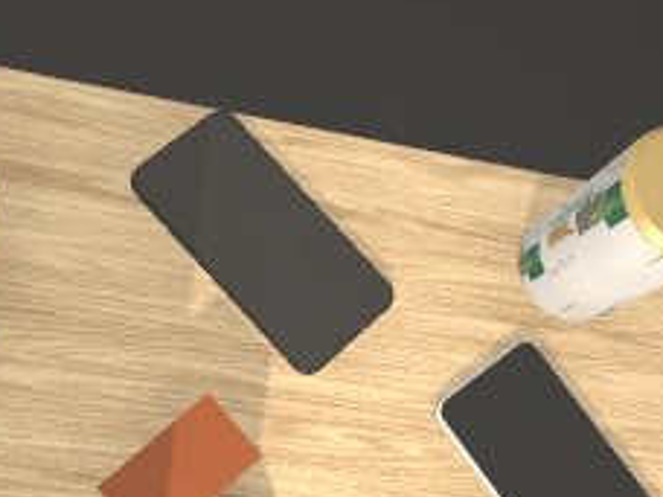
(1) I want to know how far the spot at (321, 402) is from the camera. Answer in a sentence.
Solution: The depth is 40.2cm.
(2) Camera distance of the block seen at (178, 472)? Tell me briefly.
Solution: Maybe 33.9cm.
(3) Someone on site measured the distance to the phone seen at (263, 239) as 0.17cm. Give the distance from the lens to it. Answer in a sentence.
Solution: Roughly 41.9cm. The 0.17cm figure must have the wrong number or unit.
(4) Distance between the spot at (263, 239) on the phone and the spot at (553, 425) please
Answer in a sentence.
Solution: That's roughly 19.3cm.
